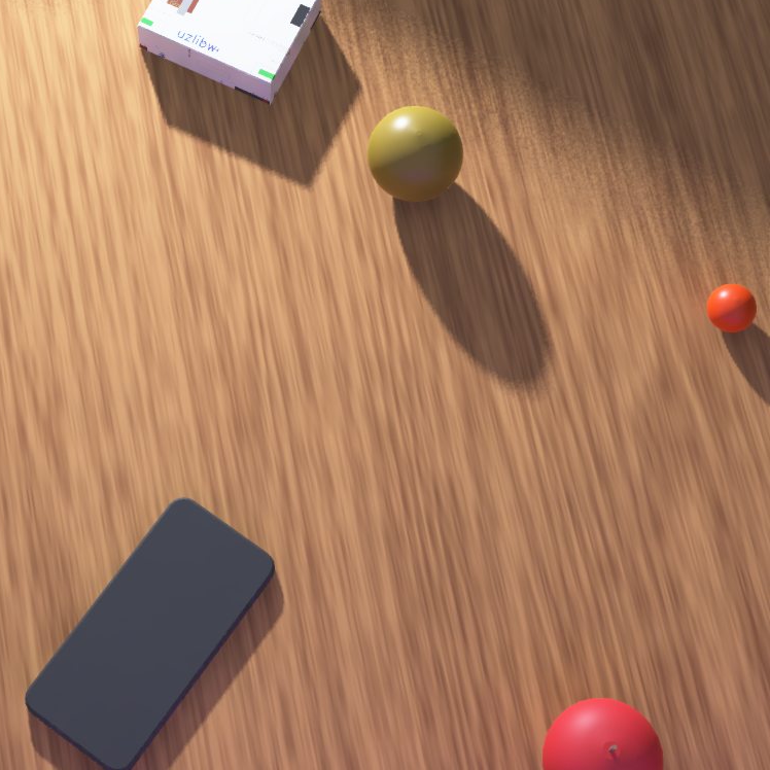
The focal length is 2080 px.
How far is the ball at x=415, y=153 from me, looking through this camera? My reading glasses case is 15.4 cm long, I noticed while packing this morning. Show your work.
Actual span ≈ 5.5 cm
Edges: (368, 153), (462, 153)
Span in the image = 462 - 368 = 94 px
Depth = focal length × actual span / span in the image = 2080 × 5.5 / 94 = 121.7 cm
